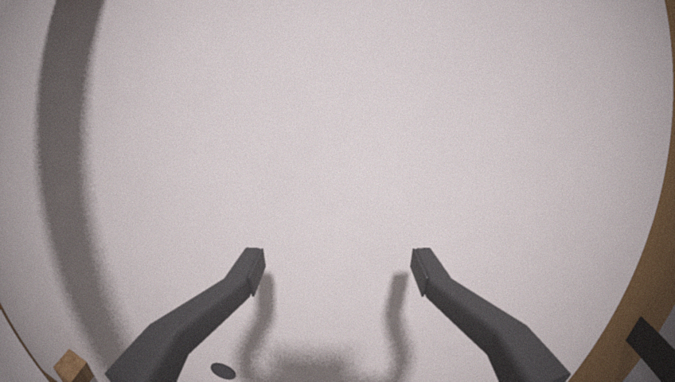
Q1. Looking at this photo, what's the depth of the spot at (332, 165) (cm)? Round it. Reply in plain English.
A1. The range from the camera to the spot at (332, 165) is 14 cm.

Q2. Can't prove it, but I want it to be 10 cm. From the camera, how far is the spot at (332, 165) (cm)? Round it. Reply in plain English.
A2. The spot at (332, 165) sits 14 cm from the camera.

